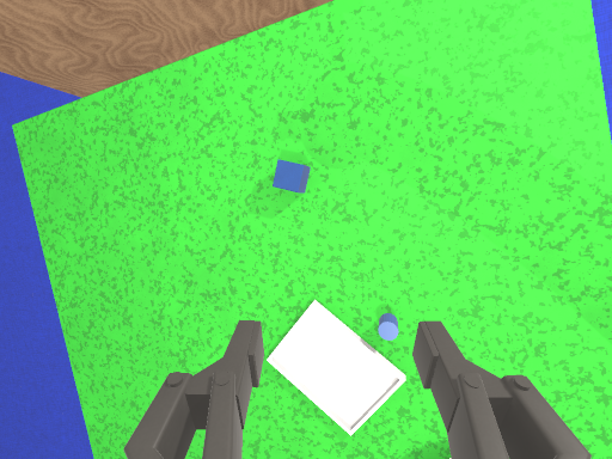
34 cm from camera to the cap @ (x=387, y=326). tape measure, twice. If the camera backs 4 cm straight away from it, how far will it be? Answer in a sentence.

Going by the figure you gave, it's 38 cm.

